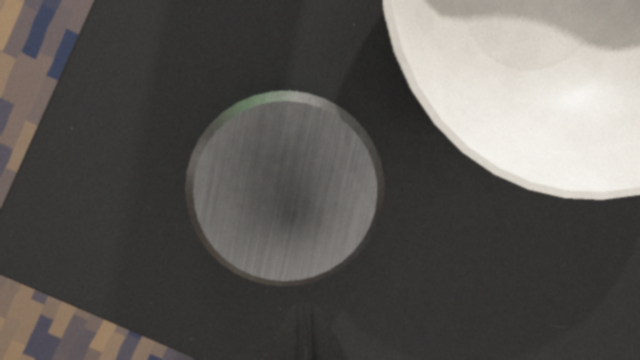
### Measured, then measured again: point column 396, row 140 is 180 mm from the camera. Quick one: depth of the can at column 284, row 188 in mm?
That's 153 mm.

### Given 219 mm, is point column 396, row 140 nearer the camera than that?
Yep.

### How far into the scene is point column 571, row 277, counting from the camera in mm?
It's 195 mm away.

